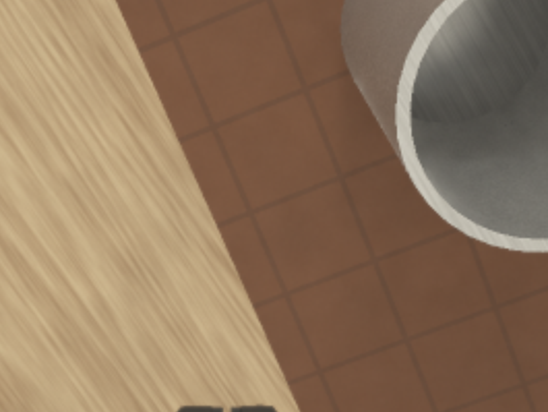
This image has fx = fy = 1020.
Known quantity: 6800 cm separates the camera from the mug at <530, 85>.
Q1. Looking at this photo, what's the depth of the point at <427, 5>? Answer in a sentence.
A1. I'd say 21.8 cm.

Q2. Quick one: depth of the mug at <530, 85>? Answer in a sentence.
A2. 6800 cm can't be right. It looks like about 31.5 cm.

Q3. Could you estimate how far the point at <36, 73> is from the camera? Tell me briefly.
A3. About 31.4 cm.

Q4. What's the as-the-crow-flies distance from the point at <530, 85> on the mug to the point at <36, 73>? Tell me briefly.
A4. Somewhere around 15.1 cm.

